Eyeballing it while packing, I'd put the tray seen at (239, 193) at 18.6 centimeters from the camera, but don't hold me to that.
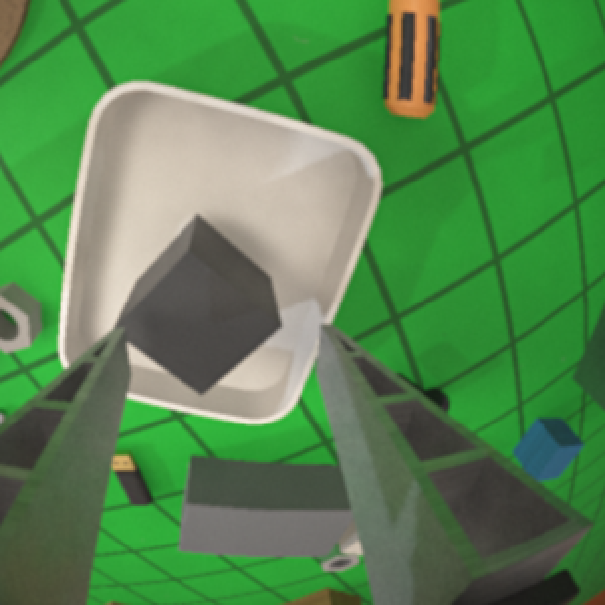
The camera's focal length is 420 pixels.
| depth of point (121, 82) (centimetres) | 11.9 |
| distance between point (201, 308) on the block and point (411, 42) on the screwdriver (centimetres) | 10.8 |
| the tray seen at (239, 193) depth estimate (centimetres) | 14.2 |
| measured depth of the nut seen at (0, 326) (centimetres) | 14.8 |
